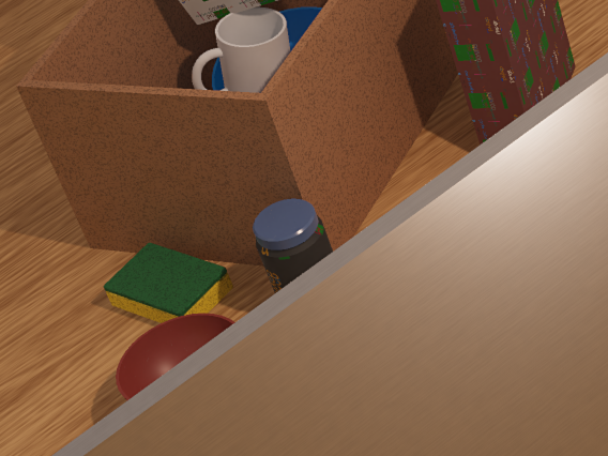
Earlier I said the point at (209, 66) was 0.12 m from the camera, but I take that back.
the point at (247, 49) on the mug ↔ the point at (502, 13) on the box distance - 0.29 m
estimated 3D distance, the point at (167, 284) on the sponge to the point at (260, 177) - 0.16 m
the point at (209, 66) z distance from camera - 2.55 m
